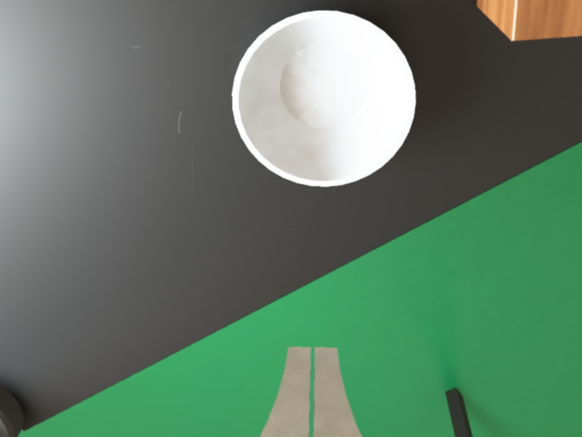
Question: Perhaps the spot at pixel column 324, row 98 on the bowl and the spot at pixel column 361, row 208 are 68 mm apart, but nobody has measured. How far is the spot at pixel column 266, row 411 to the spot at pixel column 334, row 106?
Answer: 1632 mm

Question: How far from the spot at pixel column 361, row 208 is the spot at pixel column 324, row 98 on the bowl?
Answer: 79 mm

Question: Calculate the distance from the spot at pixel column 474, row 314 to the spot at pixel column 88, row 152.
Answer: 1416 mm

